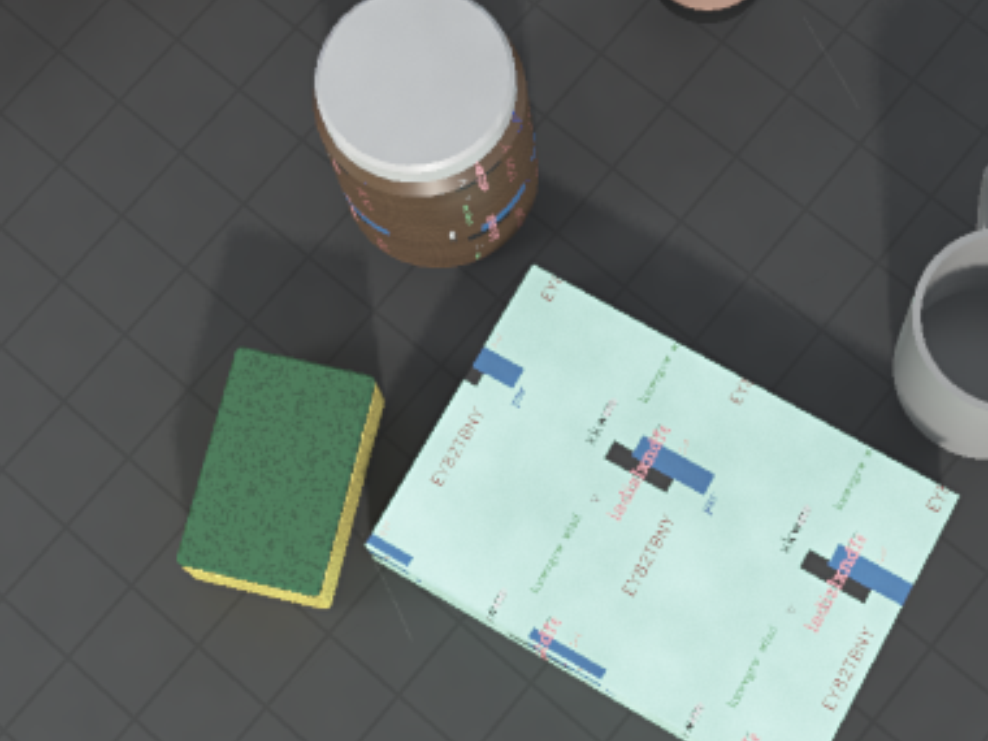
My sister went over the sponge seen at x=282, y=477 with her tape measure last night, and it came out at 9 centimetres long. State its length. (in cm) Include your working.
True size = 9.0 cm (as stated)
There's nothing to calculate: the length is 9.0 cm.
